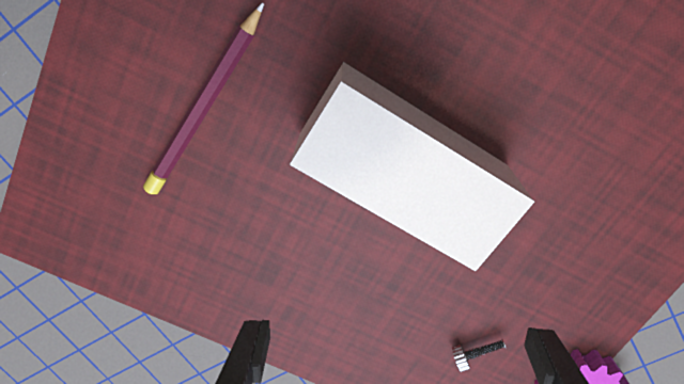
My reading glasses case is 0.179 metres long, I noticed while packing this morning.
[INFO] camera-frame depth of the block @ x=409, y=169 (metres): 0.226
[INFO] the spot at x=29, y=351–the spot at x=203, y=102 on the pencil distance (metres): 0.204
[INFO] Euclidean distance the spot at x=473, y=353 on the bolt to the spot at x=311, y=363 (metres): 0.097
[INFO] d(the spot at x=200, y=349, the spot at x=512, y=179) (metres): 0.209
